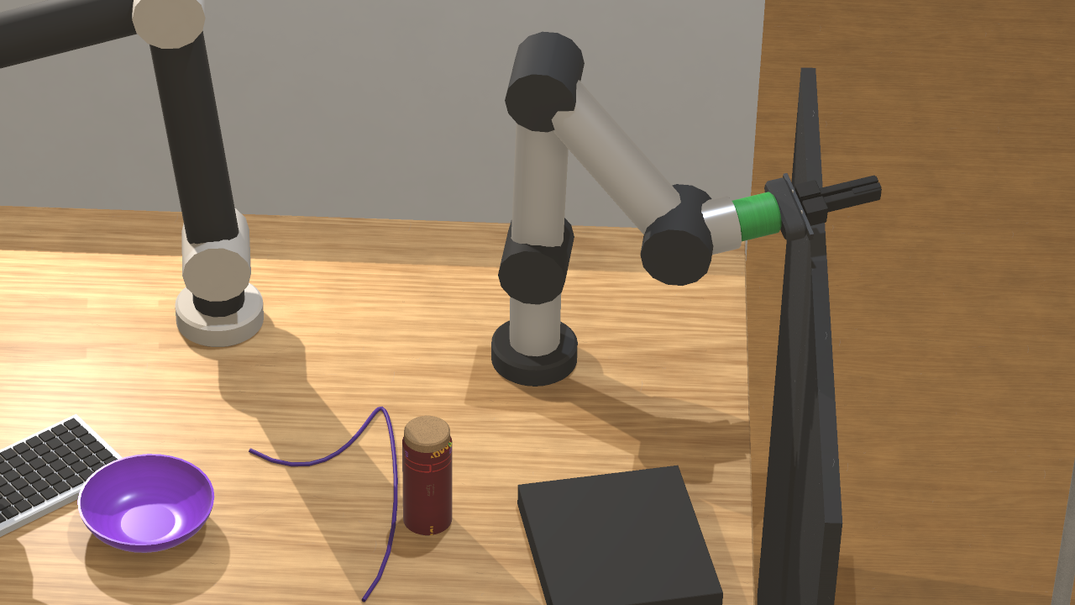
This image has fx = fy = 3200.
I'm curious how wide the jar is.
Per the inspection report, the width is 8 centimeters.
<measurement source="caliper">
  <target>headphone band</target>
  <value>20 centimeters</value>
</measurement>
8 centimeters
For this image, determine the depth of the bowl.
roughly 538 centimeters
